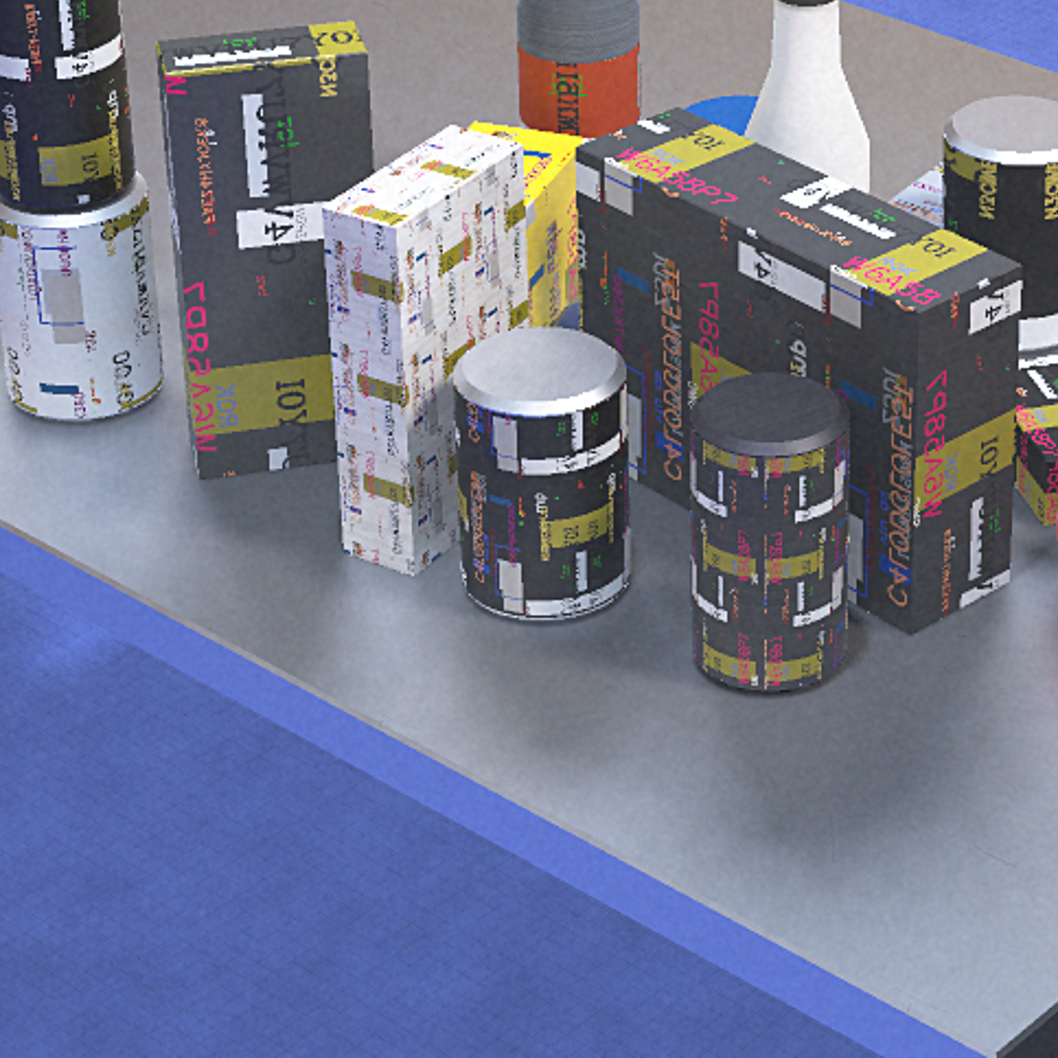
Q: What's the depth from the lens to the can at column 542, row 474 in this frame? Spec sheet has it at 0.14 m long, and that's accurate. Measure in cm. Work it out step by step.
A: True size ≈ 14.0 cm, as given
Opposite edges: (539, 327), (545, 620)
Size in the image = sqrt((545 - 539)^2 + (620 - 327)^2) = 293 px
Focal length ≈ 3510 px
Distance from the camera = focal length * true size / size in the image = 3510 * 14.0 / 293 = 167.7 cm
